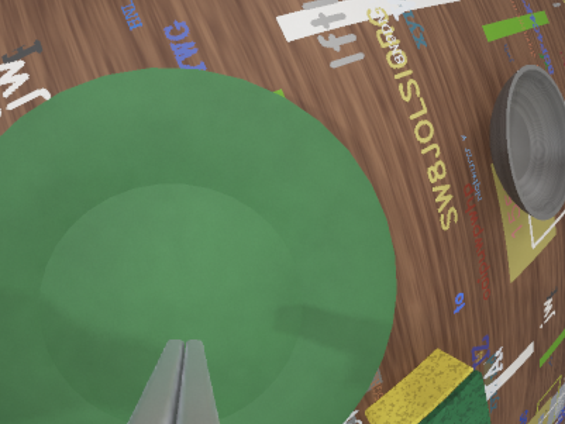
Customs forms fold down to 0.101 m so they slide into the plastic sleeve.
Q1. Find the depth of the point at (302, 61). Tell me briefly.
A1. Around 0.159 m.

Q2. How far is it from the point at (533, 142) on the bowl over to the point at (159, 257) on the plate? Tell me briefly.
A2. Straight line: 0.252 m.

